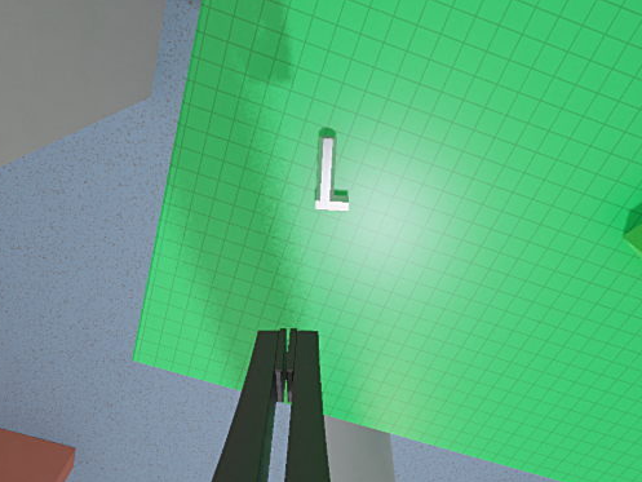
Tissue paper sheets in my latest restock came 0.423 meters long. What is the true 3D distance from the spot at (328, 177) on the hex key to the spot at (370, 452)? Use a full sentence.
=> A straight line from the spot at (328, 177) on the hex key to the spot at (370, 452) would be 0.391 meters long.
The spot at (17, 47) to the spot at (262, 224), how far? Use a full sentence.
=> A straight line from the spot at (17, 47) to the spot at (262, 224) would be 0.378 meters long.
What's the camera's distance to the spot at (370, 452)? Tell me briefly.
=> The depth of the spot at (370, 452) is 0.505 meters.
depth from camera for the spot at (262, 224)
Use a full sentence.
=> The distance from the camera to the spot at (262, 224) is 0.25 meters.
